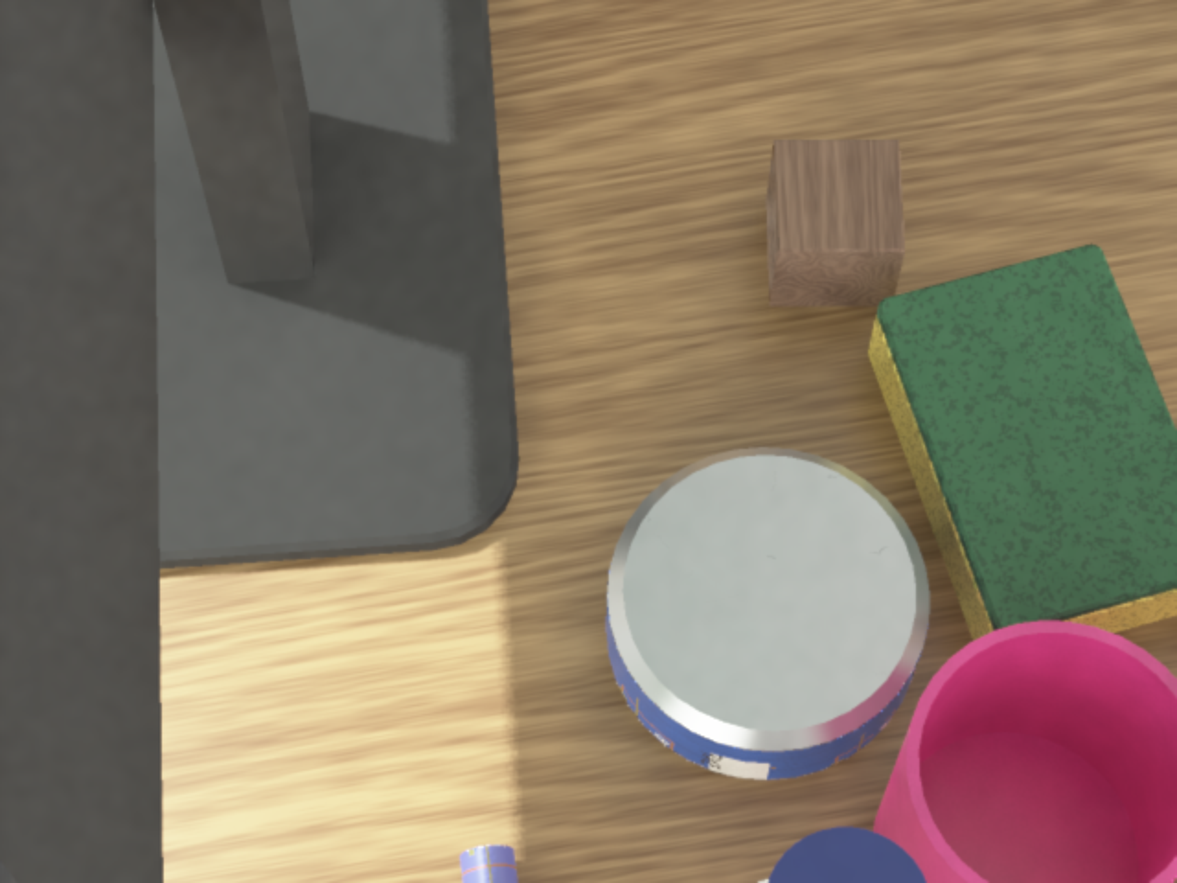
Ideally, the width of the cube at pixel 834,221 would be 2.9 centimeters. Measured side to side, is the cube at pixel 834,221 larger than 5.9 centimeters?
no
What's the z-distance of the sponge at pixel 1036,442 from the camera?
73.3 centimeters
